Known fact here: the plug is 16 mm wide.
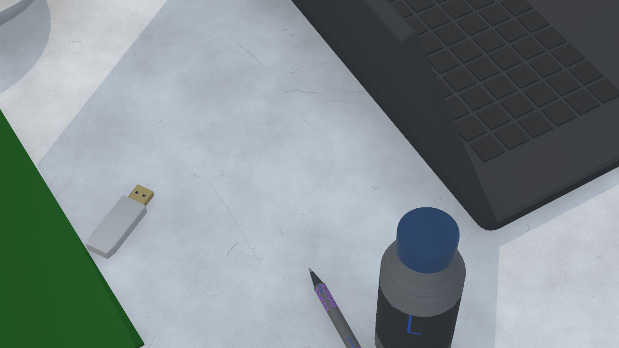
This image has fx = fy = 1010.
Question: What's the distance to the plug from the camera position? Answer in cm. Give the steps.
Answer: Physical size ≈ 1.6 cm, as given
Edges: (109, 211), (132, 229)
Size in the image = √((132 - 109)² + (229 - 211)²) = 29 px
Depth = focal length × physical size / size in the image = 1010 × 1.6 / 29 = 55.7 cm
